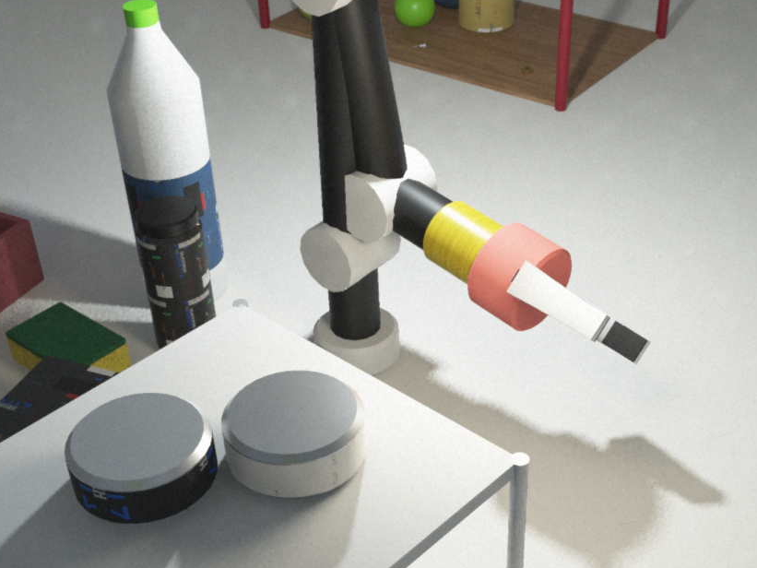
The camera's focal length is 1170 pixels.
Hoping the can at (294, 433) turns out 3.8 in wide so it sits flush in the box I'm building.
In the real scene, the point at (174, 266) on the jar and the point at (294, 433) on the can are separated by 18.1 in, point to point.
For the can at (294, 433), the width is 3.2 in.
